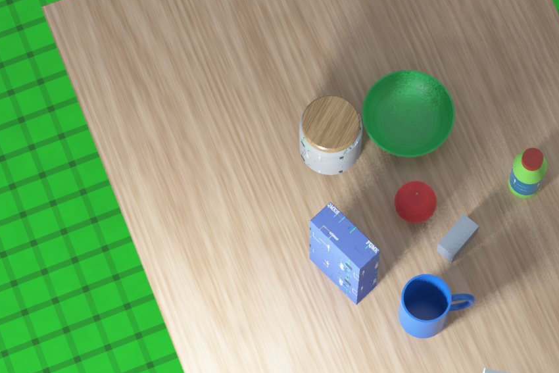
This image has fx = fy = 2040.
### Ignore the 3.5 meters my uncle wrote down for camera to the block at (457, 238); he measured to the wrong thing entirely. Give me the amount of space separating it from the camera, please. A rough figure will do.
2.9 meters

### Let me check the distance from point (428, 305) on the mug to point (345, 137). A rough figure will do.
0.3 meters

